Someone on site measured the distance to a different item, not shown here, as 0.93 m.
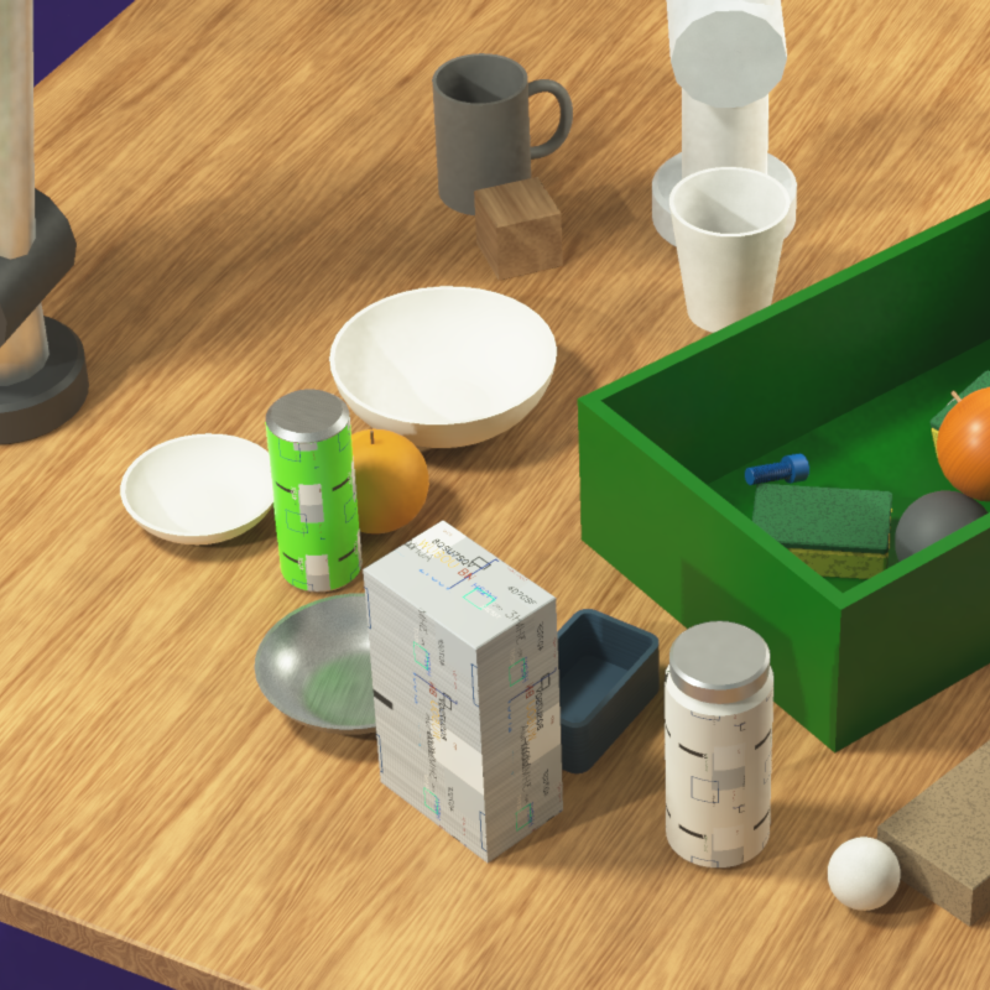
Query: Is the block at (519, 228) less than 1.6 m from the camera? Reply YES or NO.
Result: NO.
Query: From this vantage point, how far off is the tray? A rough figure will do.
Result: 2.1 m.
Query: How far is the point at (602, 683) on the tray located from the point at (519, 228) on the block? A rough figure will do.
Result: 0.4 m.
